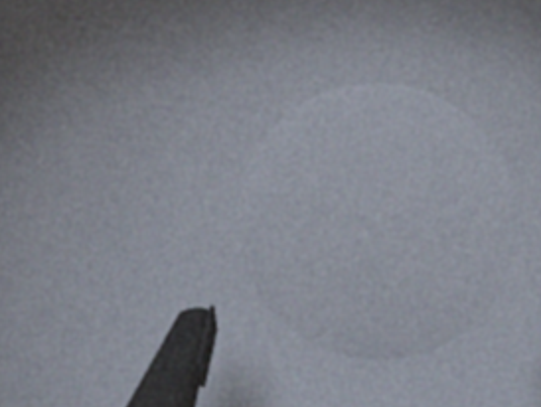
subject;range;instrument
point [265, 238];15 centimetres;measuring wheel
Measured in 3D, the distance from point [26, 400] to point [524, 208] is 10 centimetres.
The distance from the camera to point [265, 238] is 15 centimetres.
